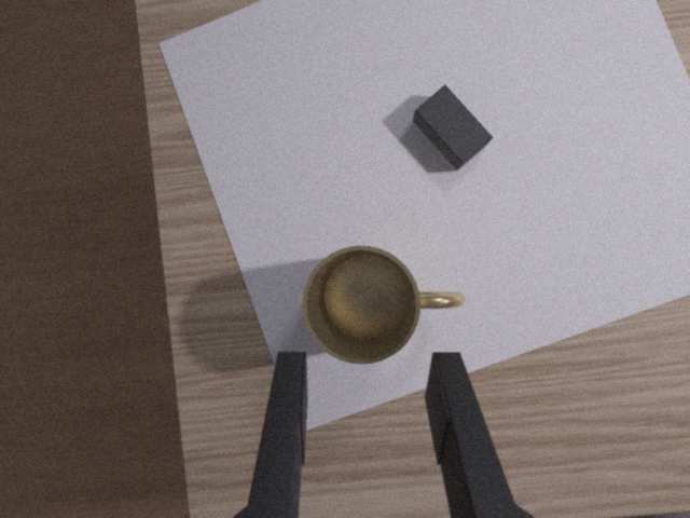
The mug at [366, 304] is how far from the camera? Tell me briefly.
The mug at [366, 304] sits about 42.4 centimeters away.
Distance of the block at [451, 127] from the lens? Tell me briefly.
That's 39.7 centimeters.
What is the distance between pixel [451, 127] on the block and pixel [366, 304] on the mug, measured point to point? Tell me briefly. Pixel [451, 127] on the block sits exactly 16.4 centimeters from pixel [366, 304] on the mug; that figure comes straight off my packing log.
It comes to 16.4 centimeters.
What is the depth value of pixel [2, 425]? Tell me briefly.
It's 133.6 centimeters away.
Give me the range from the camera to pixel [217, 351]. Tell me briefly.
The depth is 43.8 centimeters.
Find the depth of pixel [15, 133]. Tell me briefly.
That's 135.6 centimeters.
